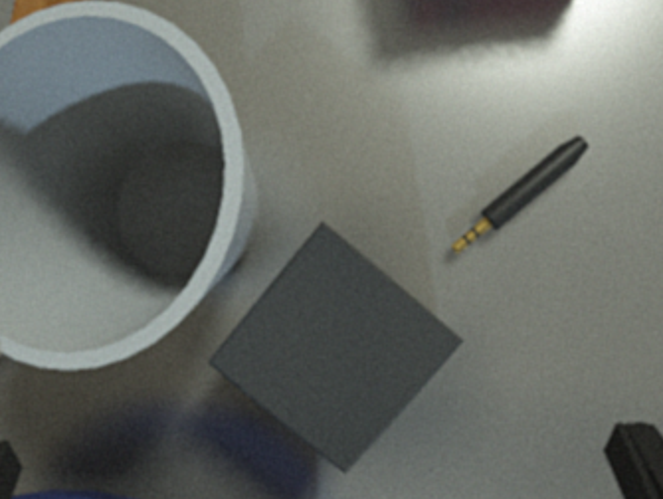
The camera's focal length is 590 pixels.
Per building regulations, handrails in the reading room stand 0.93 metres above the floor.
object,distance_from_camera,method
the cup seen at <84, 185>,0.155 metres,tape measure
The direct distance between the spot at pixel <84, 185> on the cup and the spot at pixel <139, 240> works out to 0.028 metres.
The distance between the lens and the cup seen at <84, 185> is 0.155 metres.
